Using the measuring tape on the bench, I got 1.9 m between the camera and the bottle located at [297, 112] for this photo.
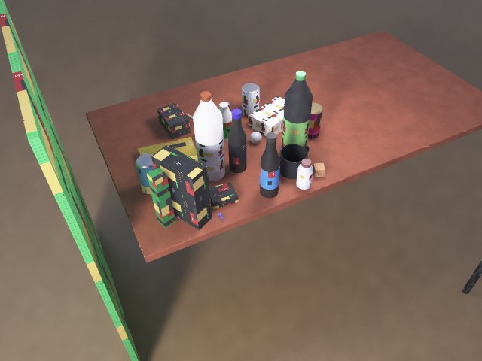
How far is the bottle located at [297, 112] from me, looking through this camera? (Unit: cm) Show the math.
Depth = 190.0 cm (your figure)
Answer: 190.0 cm
